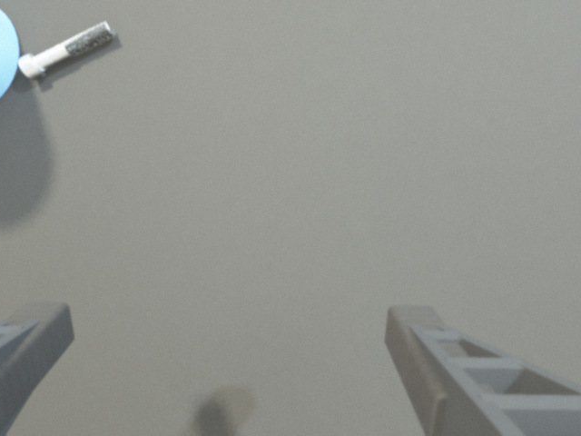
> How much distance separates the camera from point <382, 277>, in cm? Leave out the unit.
14.3
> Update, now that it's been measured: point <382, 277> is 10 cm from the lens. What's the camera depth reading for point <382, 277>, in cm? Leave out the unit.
10
